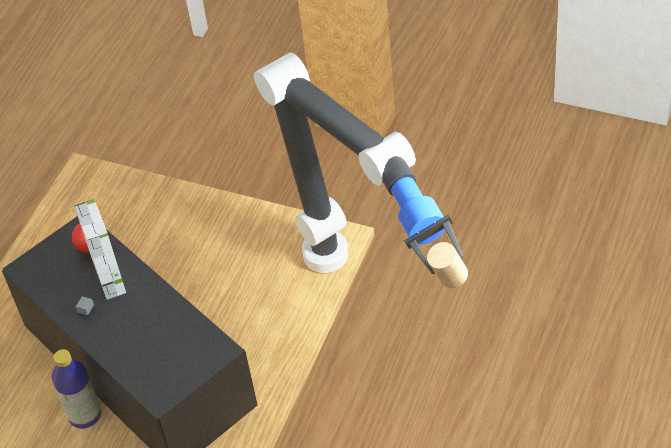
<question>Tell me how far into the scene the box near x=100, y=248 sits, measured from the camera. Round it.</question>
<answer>Approx. 262 cm.</answer>
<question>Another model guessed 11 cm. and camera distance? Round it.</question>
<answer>Approx. 262 cm.</answer>
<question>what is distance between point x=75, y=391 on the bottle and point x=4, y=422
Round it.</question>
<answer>Approx. 21 cm.</answer>
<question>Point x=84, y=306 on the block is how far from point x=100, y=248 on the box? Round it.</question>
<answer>Approx. 14 cm.</answer>
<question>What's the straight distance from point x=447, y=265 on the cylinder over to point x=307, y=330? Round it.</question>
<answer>Approx. 52 cm.</answer>
